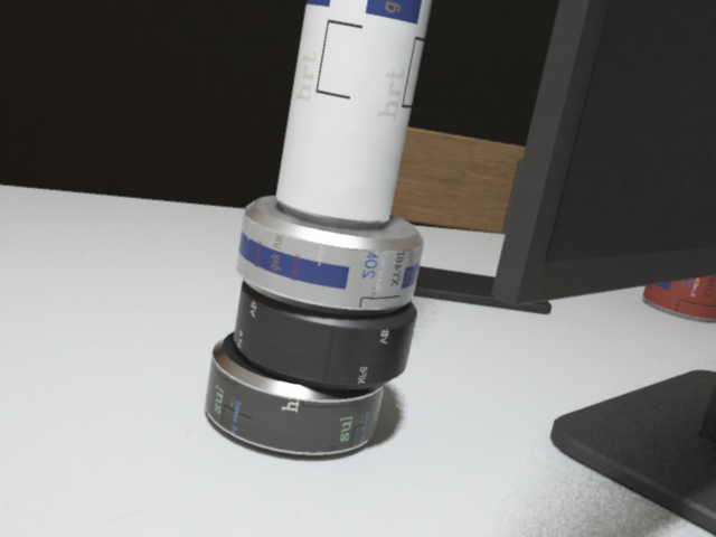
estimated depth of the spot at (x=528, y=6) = 350.8 centimetres.
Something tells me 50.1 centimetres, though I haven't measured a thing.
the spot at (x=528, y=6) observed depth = 350.8 centimetres.
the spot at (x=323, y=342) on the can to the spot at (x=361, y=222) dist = 5.5 centimetres.
